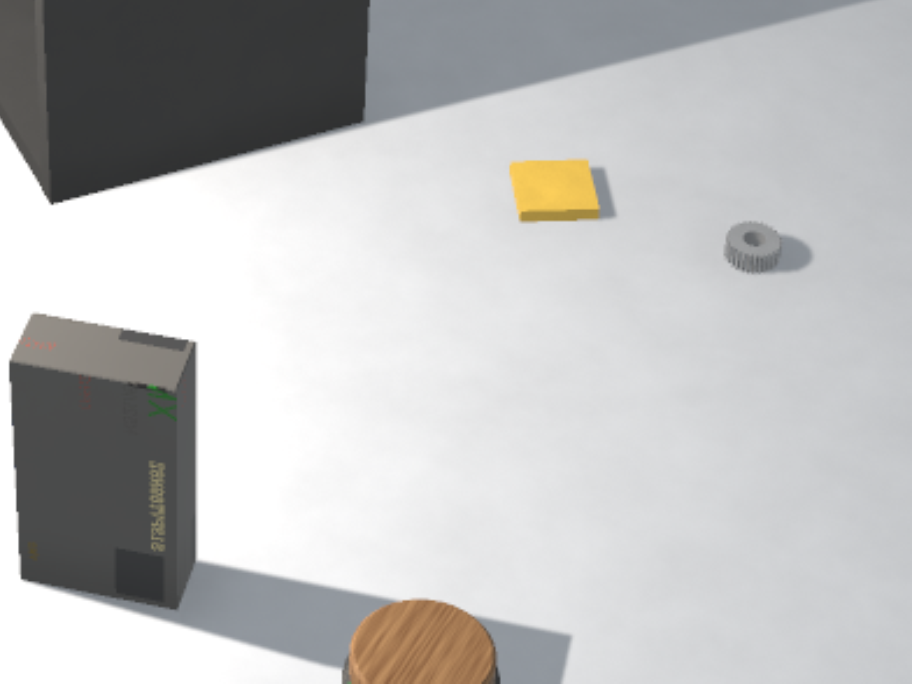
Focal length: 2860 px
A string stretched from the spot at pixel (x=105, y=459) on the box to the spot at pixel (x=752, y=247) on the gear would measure 0.5 m.
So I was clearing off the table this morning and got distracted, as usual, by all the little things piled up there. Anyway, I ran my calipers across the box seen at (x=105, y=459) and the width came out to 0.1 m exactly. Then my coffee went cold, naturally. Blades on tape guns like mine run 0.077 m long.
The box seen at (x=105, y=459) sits 1.6 m from the camera.
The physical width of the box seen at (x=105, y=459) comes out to 0.1 m.
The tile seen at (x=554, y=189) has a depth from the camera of 1.9 m.
